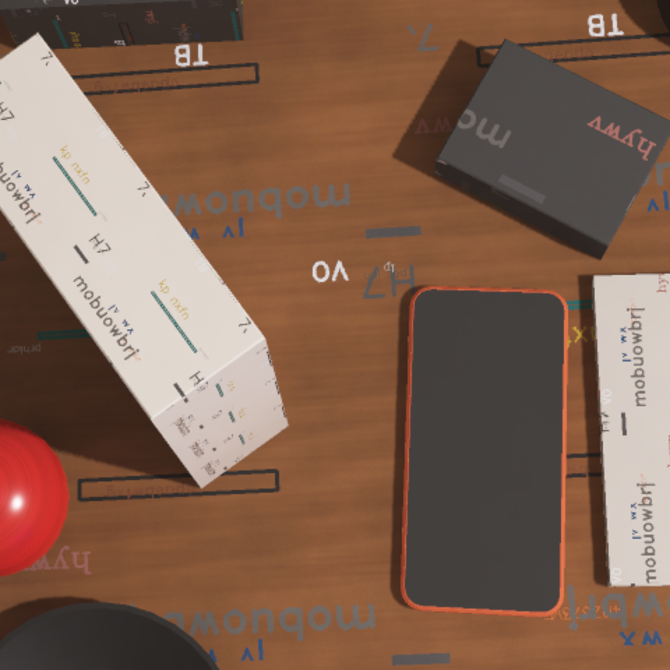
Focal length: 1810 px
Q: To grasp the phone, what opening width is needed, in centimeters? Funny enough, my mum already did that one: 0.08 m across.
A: 8 centimetres
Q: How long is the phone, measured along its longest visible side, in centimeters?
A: It's 16.7 centimetres long.
